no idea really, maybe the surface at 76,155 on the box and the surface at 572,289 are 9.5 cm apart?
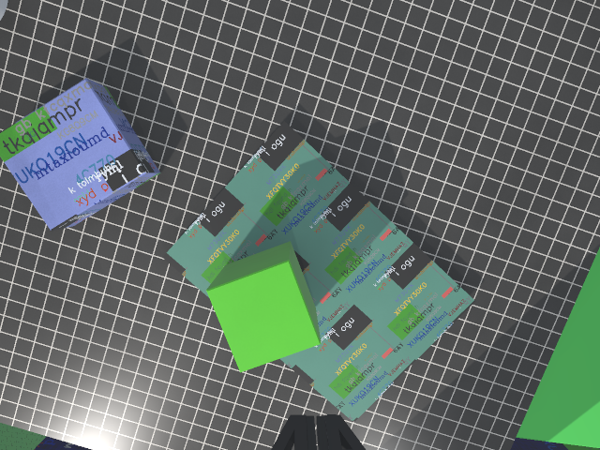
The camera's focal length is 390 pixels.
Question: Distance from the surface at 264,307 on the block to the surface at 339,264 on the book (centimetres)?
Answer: Somewhere around 7.3 cm.

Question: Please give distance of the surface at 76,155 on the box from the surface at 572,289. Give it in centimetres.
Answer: That's roughly 33.6 cm.

